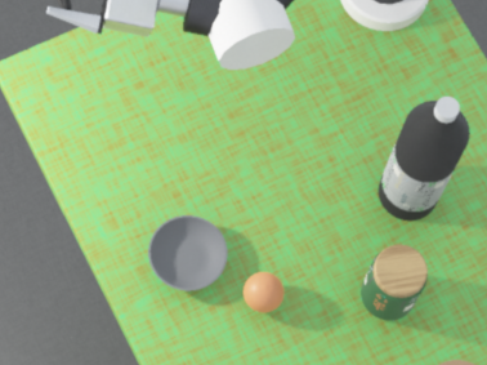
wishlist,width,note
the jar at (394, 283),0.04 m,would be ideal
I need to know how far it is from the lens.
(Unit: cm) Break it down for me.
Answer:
Physical size ≈ 7.6 cm
Opposite edges: (368, 269), (419, 295)
Size in pixels = √((419 − 368)² + (295 − 269)²) = 57 px
Focal length ≈ 1640 px
Depth = focal length × physical size / size in pixels = 1640 × 7.6 / 57 = 218.7 cm
